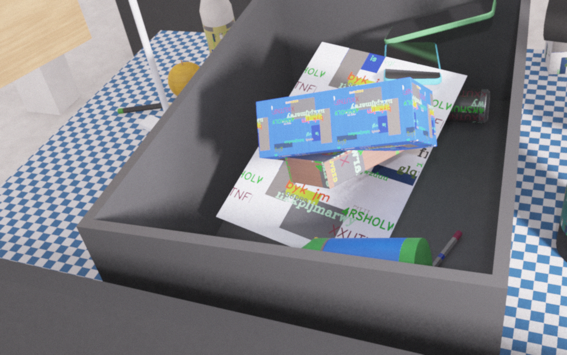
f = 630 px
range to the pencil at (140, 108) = 118.5 centimeters
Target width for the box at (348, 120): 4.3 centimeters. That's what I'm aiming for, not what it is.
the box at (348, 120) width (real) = 6.4 centimeters
